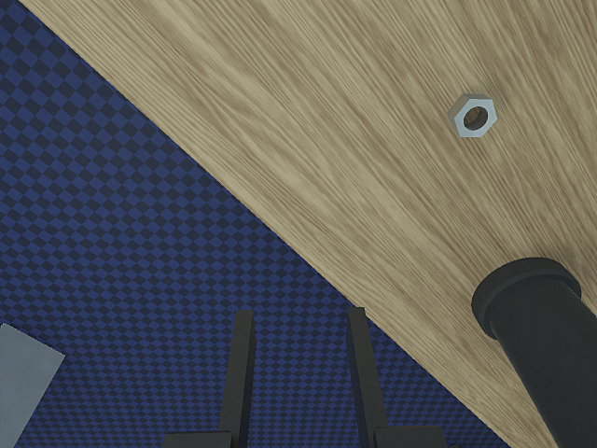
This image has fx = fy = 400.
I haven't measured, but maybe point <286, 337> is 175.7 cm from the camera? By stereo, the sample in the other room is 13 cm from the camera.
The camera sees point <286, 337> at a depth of 129.8 cm.
